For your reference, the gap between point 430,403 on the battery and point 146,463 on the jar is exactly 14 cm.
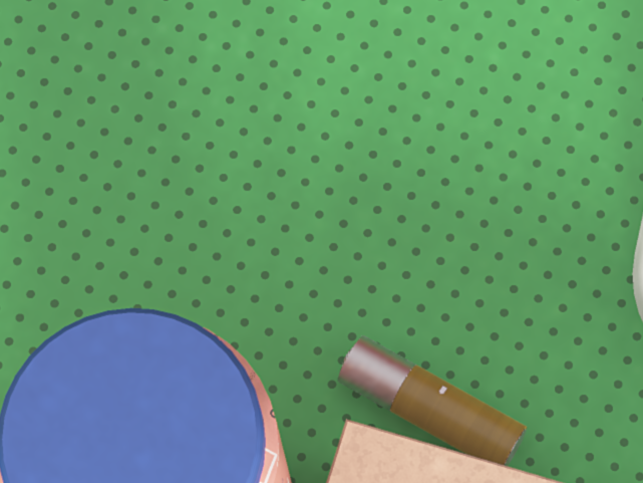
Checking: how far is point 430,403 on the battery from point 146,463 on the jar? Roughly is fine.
It comes to 14 cm.
